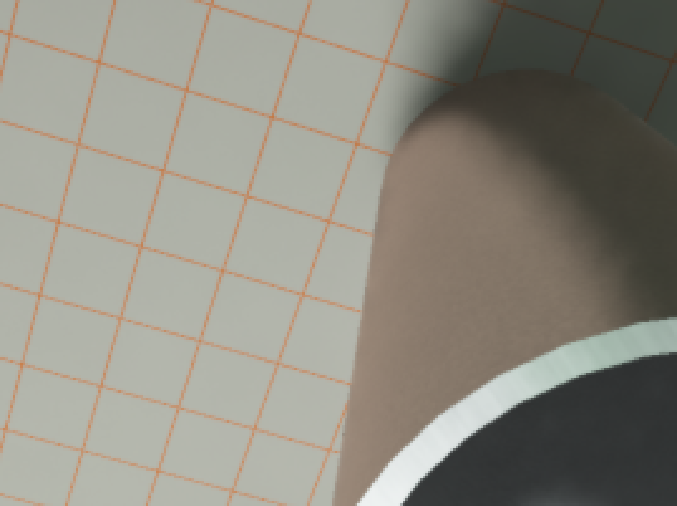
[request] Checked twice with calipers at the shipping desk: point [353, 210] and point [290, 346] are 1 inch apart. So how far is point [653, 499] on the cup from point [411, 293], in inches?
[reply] about 2.1 inches
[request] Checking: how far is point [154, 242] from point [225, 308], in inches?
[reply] about 0.6 inches
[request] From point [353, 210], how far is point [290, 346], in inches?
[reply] 1 inch
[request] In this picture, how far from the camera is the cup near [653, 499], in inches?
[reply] about 5.8 inches
